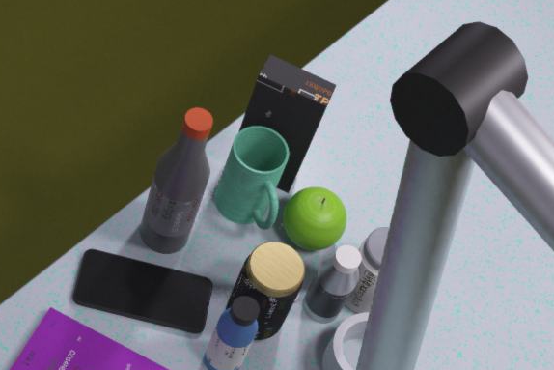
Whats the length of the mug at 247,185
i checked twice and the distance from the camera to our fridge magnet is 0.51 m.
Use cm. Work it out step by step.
Distance from the camera ≈ 162.8 cm
Opposite edges: (241, 223), (264, 126)
Size in the image = √((264 - 241)² + (223 - 126)²) = 100 px
Focal length ≈ 1360 px
Actual size = distance from the camera · size in the image / focal length = 162.8 · 100 / 1360 = 12.0 cm
